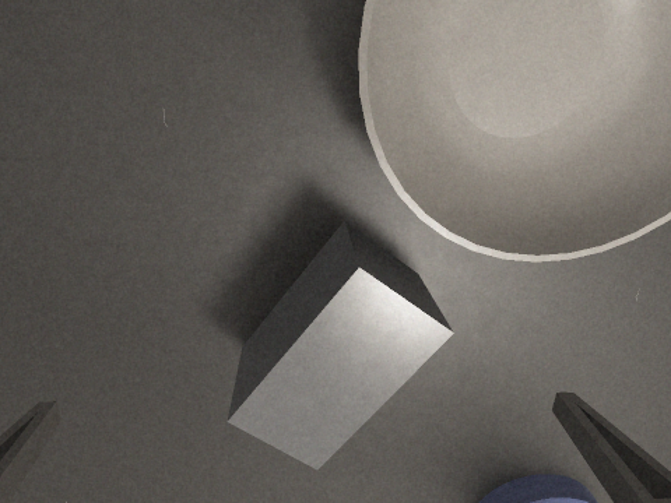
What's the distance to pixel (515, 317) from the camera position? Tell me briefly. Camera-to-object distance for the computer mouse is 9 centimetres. The camera sees pixel (515, 317) at a depth of 26 centimetres.
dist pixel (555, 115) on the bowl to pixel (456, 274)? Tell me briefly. Taking depth into account, pixel (555, 115) on the bowl and pixel (456, 274) are 9 centimetres apart.
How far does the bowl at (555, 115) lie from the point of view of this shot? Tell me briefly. Relative to the camera, the bowl at (555, 115) sits at a depth of 21 centimetres.
